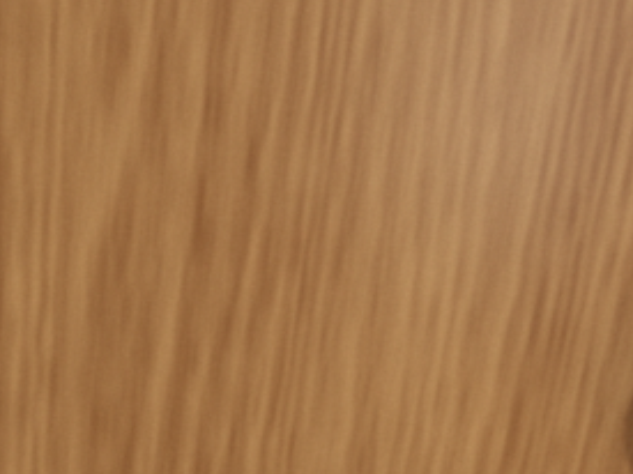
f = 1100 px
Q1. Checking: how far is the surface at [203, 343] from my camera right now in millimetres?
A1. 375 millimetres

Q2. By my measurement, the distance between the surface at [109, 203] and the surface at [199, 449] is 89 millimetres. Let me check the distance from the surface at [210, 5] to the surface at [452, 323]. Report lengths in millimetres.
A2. 126 millimetres

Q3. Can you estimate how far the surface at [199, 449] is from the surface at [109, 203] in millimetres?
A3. 89 millimetres

